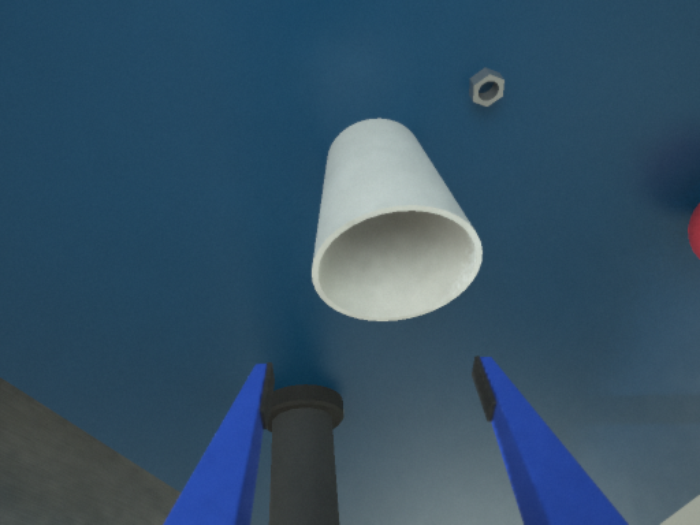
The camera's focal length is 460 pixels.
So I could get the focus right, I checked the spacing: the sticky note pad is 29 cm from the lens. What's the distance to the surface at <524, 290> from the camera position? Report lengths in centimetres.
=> about 39.1 centimeters
